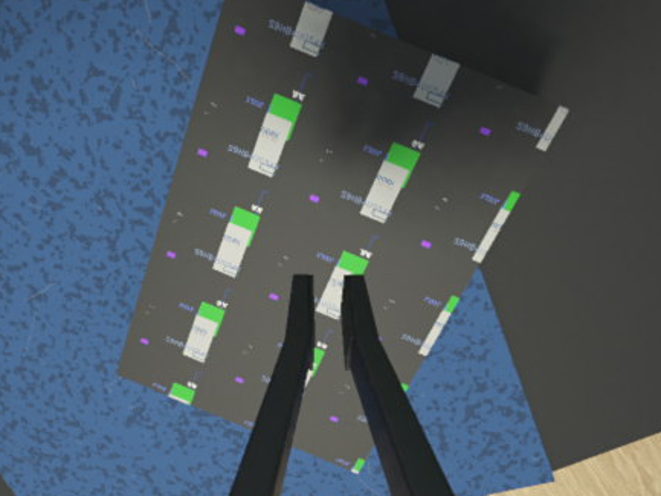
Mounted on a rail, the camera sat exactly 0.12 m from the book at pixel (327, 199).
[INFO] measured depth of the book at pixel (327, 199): 0.12 m
